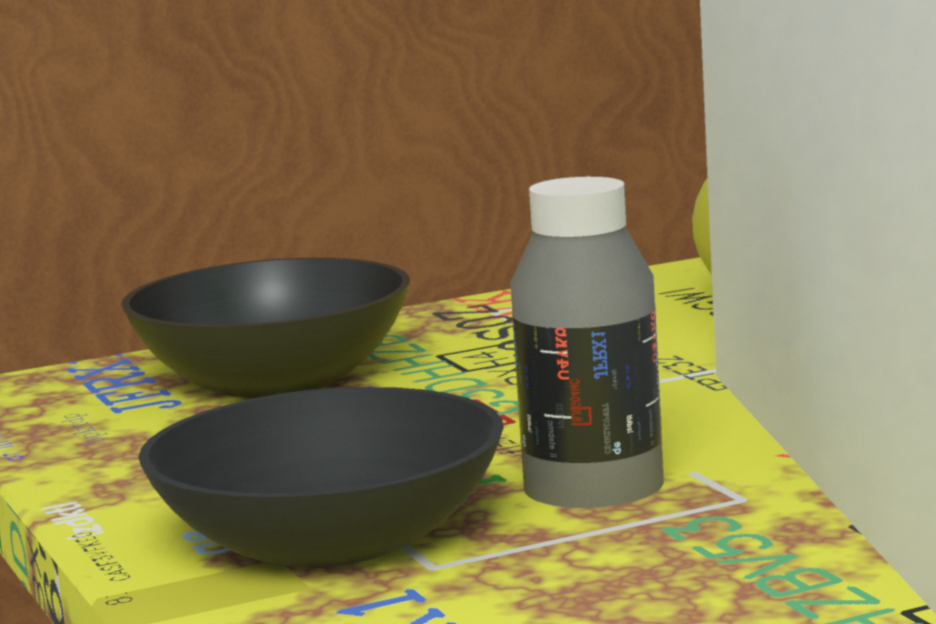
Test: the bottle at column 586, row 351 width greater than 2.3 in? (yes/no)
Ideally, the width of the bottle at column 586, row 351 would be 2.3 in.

No

